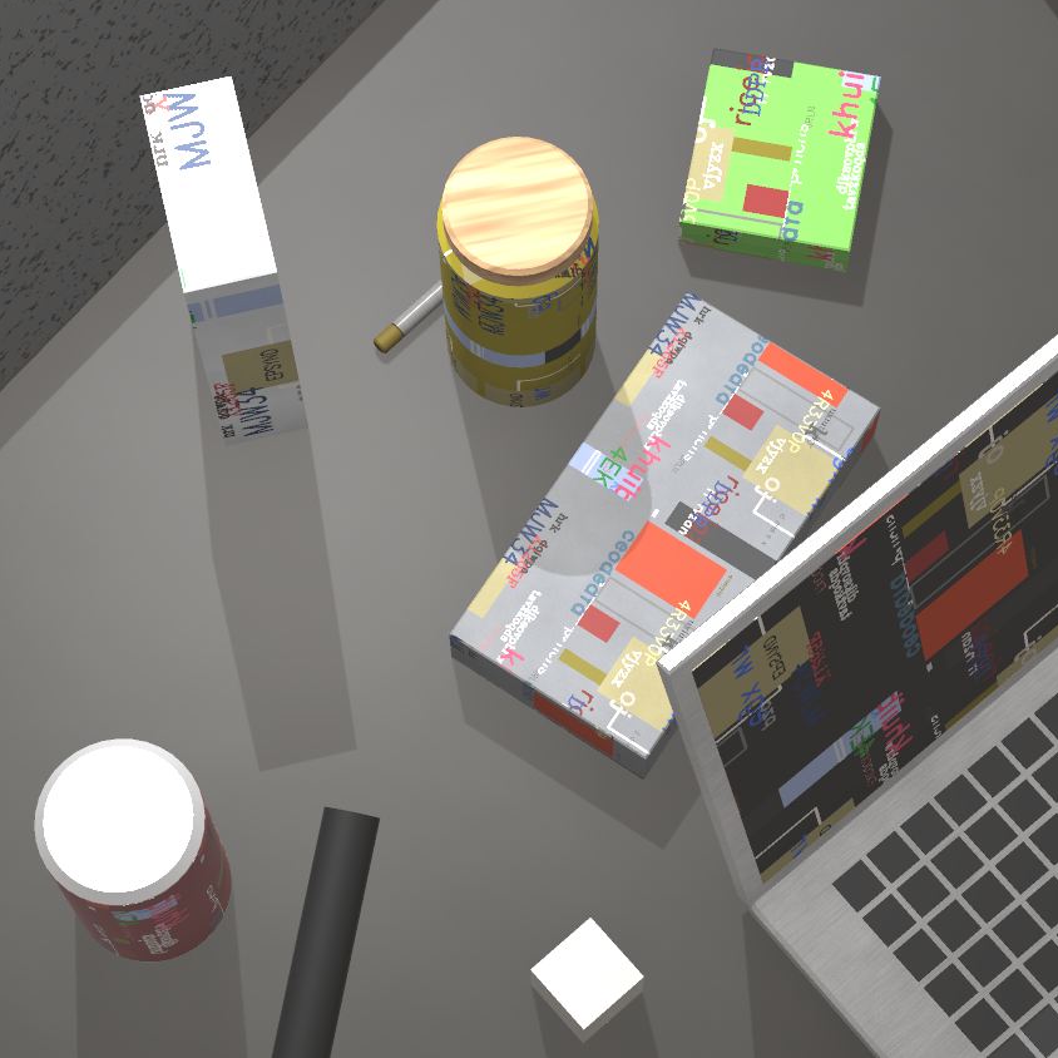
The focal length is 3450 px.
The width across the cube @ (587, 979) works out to 4 cm.
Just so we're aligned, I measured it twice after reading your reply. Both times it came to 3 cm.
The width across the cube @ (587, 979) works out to 3 cm.
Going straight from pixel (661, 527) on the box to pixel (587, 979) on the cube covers 16 cm.
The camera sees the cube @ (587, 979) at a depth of 116 cm.
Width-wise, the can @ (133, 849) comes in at 5 cm.
